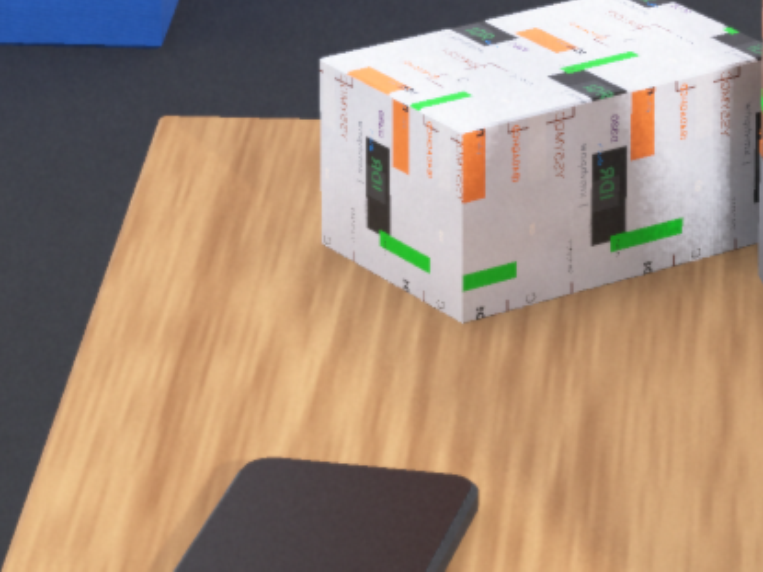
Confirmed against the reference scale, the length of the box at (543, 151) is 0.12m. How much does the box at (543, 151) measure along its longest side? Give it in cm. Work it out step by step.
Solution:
Physical size = 12.0 cm (as stated)
There's nothing to calculate: the length is 12.0 cm.
